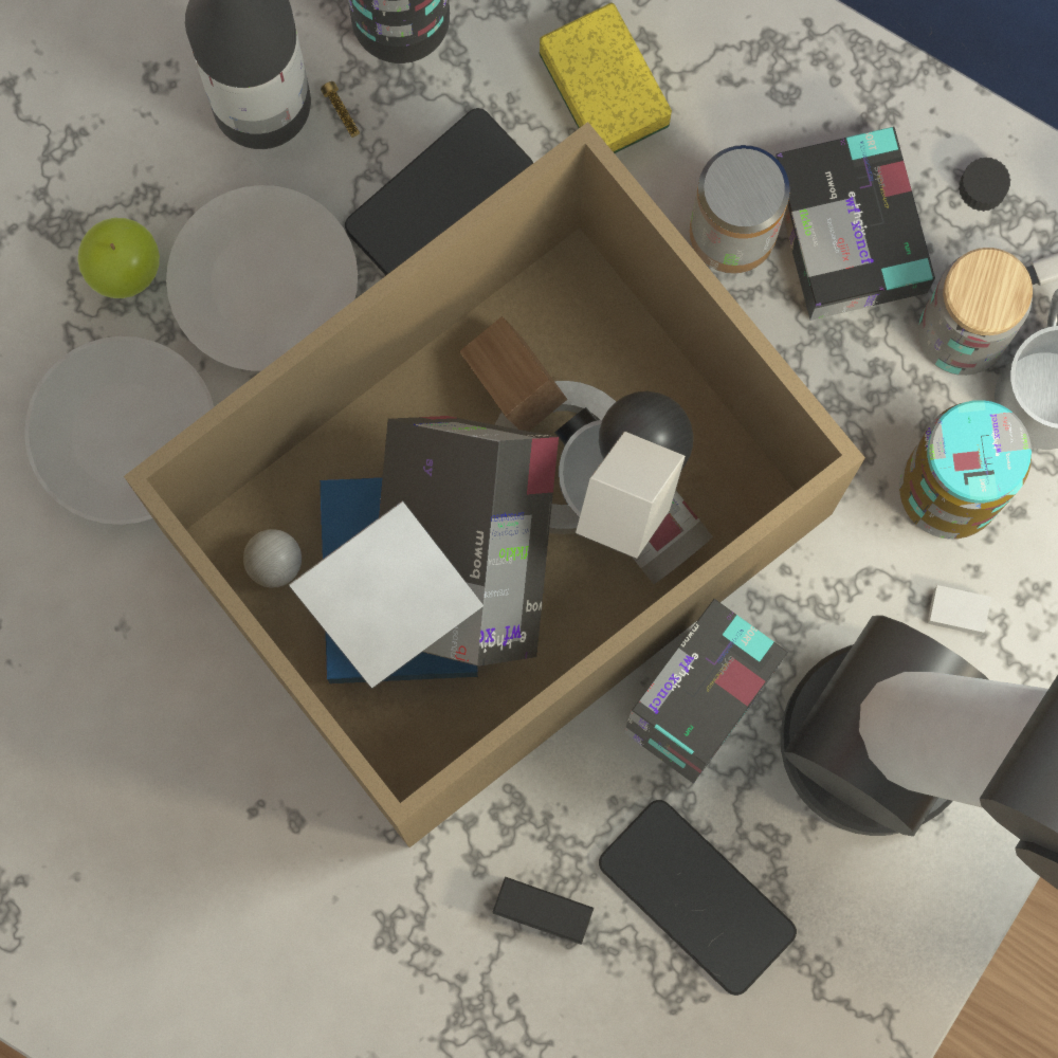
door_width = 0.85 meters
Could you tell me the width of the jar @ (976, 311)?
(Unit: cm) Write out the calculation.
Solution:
Distance from the camera: about 215.7 cm
Edge pixels: (936, 287), (1015, 335)
Size in the image = sqrt((1015 - 936)^2 + (335 - 287)^2) = 92 px
Focal length: about 3020 px
Actual size = distance from the camera * size in the image / focal length = 215.7 * 92 / 3020 = 6.6 cm
